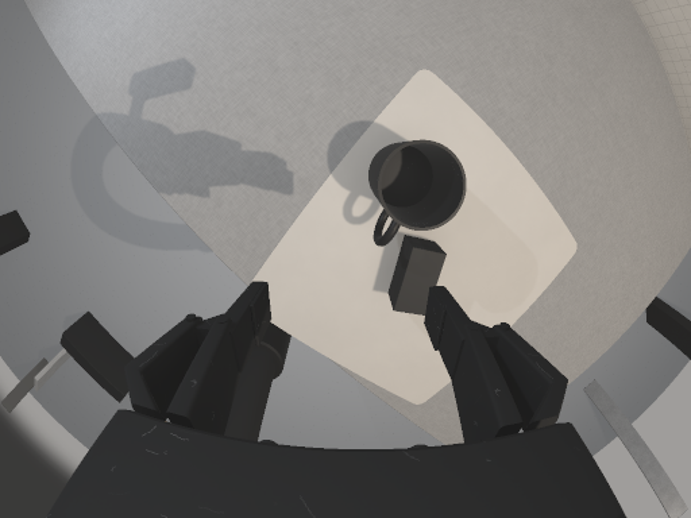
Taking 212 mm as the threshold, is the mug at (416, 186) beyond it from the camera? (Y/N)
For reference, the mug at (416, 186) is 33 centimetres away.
Y.

